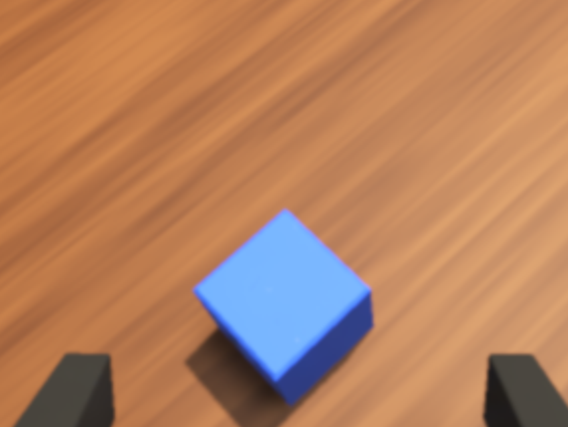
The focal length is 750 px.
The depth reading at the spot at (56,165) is 23 cm.
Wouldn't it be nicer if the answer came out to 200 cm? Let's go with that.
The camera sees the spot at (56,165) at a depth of 23 cm.
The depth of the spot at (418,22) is 23.5 cm.
